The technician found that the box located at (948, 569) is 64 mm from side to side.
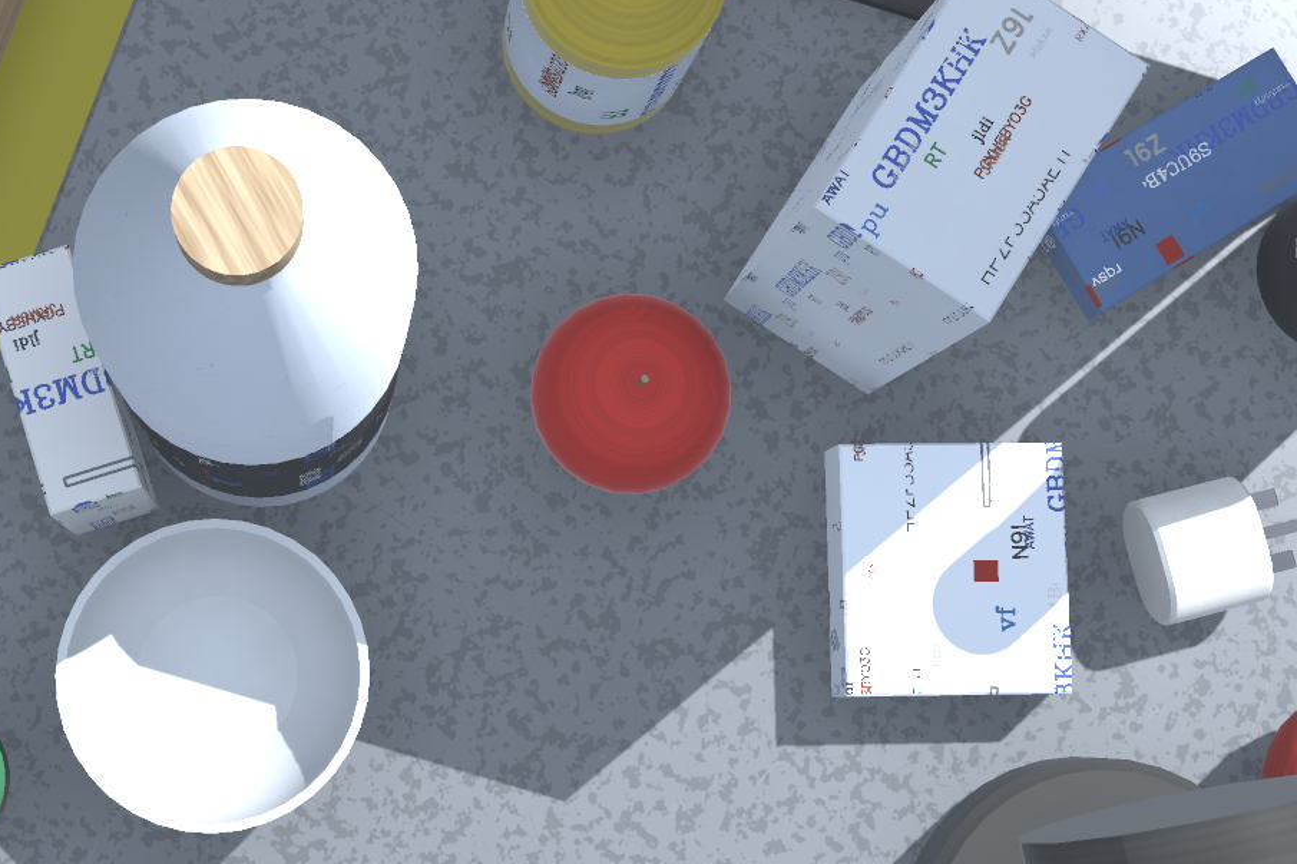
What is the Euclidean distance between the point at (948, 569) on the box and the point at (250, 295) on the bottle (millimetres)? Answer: 280
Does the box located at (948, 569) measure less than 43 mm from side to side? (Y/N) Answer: N
